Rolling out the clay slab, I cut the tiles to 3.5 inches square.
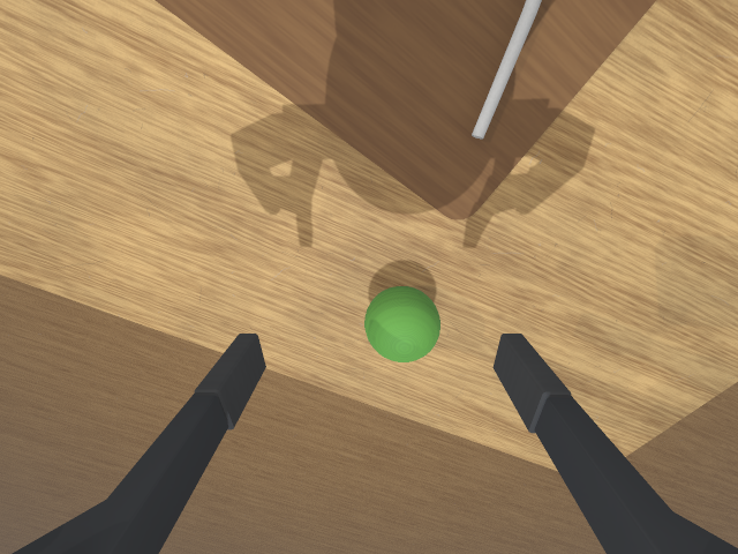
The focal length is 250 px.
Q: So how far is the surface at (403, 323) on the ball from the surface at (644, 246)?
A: 5.2 inches
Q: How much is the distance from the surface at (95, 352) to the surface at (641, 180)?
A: 70.1 inches
